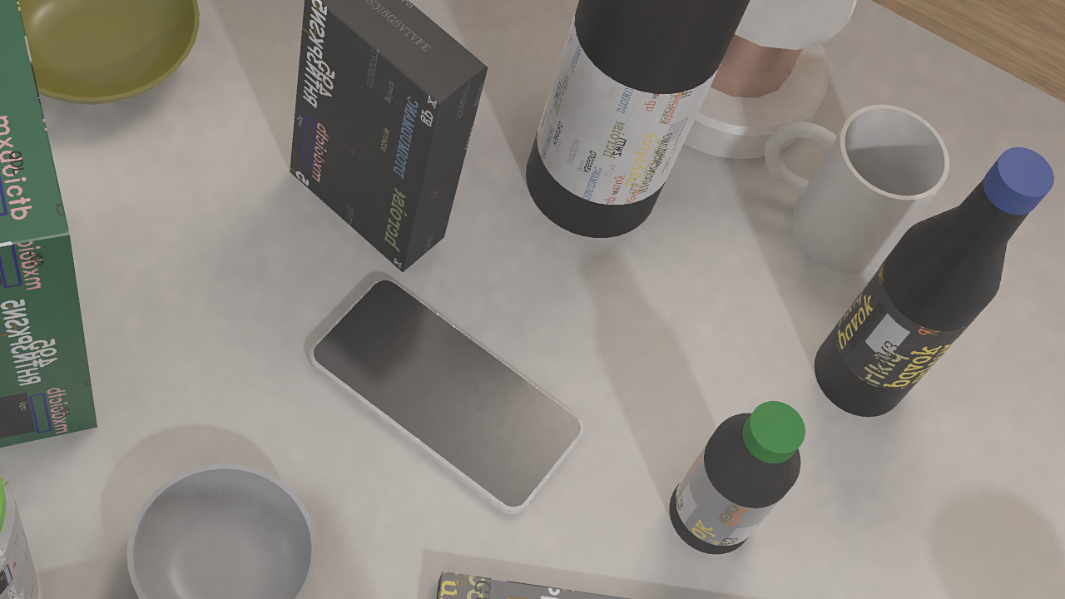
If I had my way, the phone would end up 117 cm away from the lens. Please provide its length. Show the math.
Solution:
Depth: about 91.0 cm
Edge pixels: (342, 314), (552, 474)
Apparent size = sqrt((552 - 342)^2 + (474 - 314)^2) = 264 px
Focal length: about 1550 px
Physical size = depth * apparent size / focal length = 91.0 * 264 / 1550 = 15.5 cm
